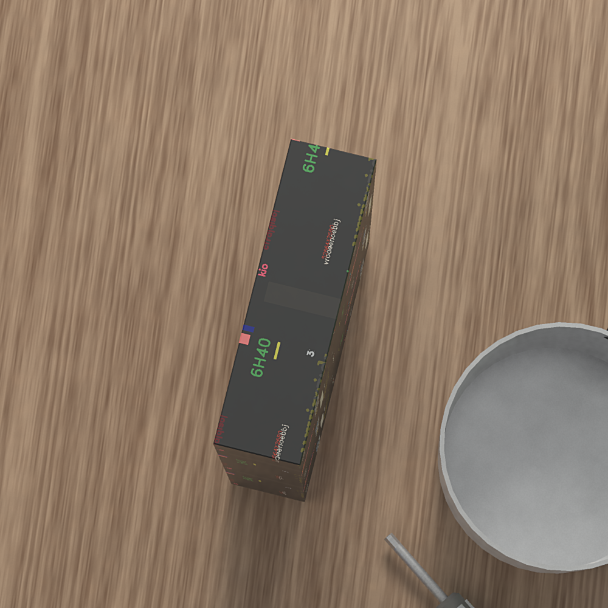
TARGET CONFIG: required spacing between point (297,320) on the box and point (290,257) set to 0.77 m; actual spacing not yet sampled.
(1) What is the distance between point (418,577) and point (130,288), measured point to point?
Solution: 0.29 m
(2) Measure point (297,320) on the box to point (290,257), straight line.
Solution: 0.04 m
